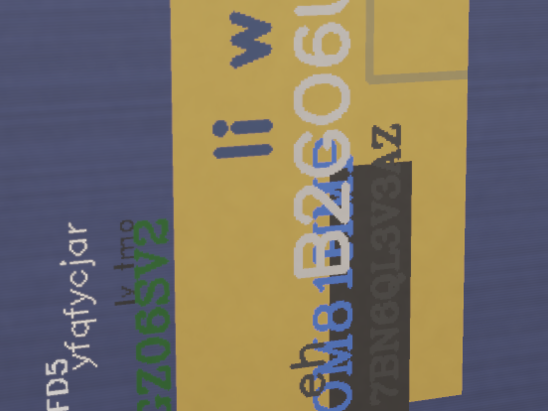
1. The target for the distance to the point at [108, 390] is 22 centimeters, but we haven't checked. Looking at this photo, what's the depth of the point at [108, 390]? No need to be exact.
23 centimeters.
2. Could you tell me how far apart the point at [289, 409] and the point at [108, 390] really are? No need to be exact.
4 centimeters.
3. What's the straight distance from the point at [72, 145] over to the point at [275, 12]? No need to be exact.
5 centimeters.
